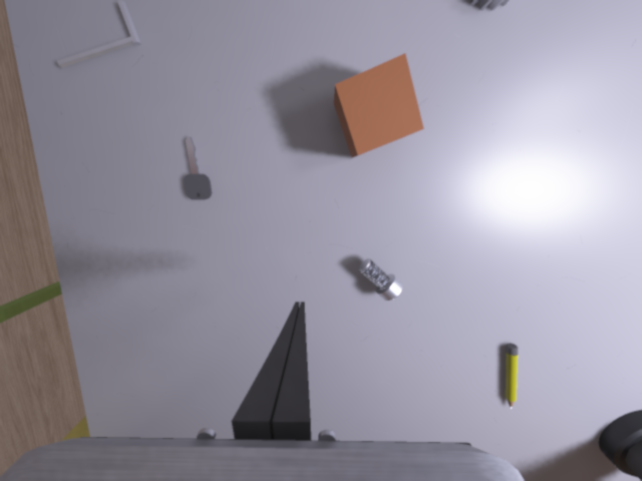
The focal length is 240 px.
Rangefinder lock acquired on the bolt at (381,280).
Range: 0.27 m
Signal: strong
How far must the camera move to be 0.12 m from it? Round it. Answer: 0.15 m
